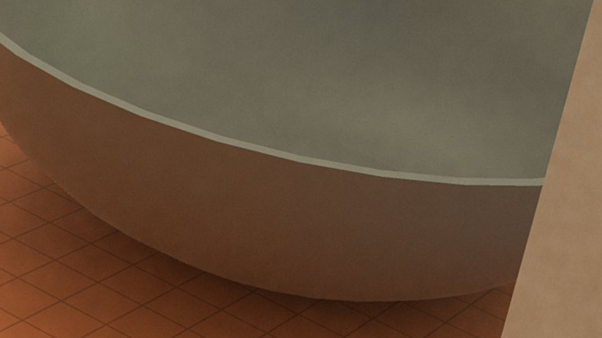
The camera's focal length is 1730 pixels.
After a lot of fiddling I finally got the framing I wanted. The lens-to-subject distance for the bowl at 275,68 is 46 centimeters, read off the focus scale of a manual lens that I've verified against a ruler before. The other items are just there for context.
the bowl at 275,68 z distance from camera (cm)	46
